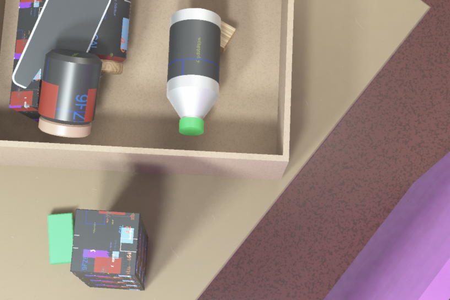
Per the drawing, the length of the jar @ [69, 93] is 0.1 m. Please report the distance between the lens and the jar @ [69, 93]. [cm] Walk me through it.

Actual size = 10.0 cm (your figure)
Edge pixels: (63, 136), (75, 50)
Size in the image = sqrt((75 - 63)**2 + (136 - 50)**2) = 87 px
Focal length ~ 1060 px
Depth = focal length * actual size / size in the image = 1060 * 10.0 / 87 = 121.8 cm
